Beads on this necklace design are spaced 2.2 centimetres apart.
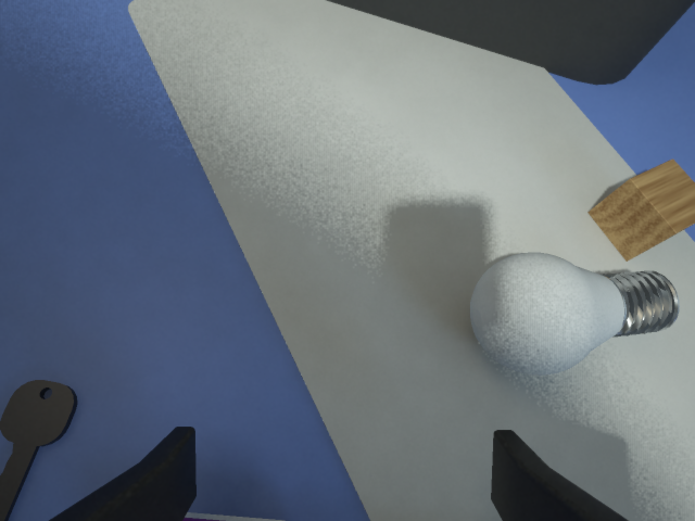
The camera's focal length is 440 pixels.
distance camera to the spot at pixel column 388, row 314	18.8 centimetres
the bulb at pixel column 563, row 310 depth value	14.8 centimetres
